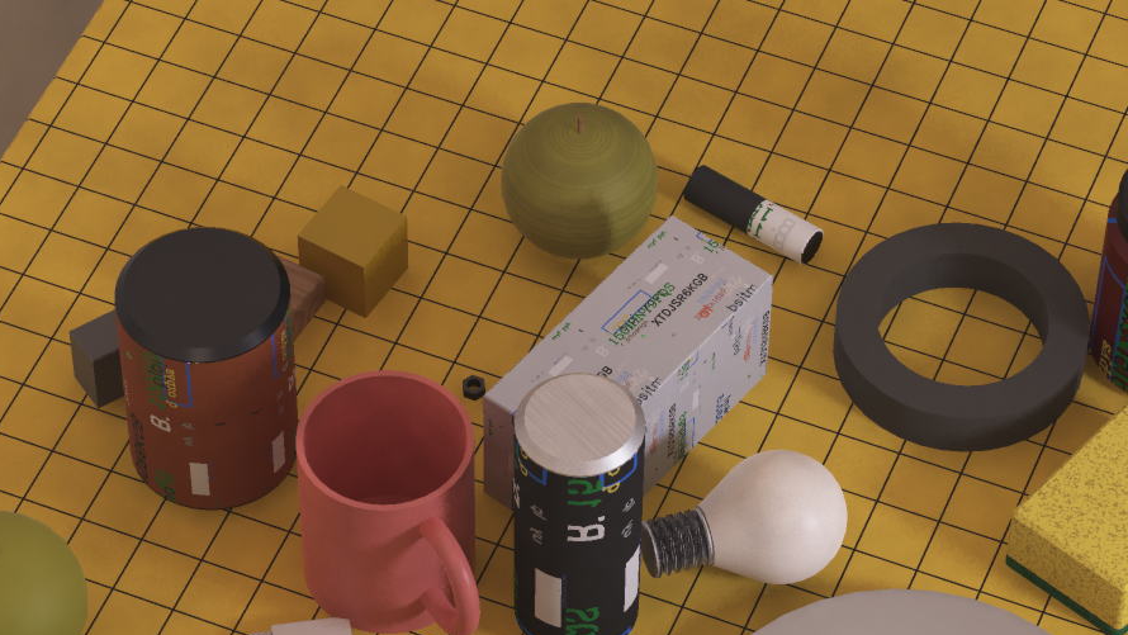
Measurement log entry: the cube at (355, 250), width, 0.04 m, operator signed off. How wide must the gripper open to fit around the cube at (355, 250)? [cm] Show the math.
Real span = 4.0 cm, as given
No estimate is needed, so the answer is 4.0 cm.
